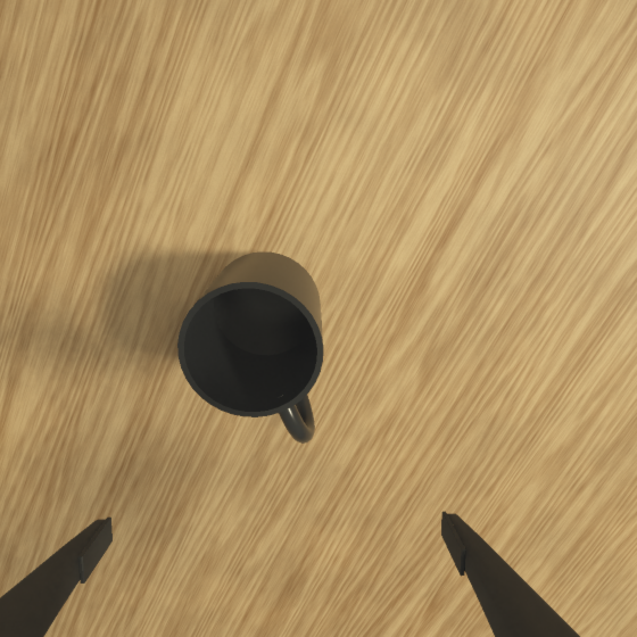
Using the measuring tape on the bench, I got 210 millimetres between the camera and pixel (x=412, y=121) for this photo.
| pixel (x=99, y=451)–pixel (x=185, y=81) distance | 190 millimetres |
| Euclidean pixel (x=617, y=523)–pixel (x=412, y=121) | 253 millimetres |
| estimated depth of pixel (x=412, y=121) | 210 millimetres |
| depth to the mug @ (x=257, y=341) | 237 millimetres |
